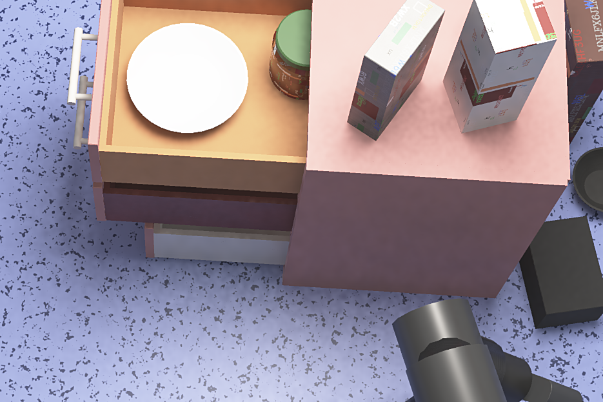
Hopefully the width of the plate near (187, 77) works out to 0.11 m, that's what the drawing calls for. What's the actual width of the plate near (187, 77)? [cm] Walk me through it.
Distance from the camera ≈ 195.8 cm
Edge pixels: (127, 78), (247, 78)
Size in pixels = 247 − 127 = 120 px
Focal length ≈ 1540 px
Physical size = distance from the camera × size in pixels ÷ focal length = 195.8 × 120 ÷ 1540 = 15.3 cm
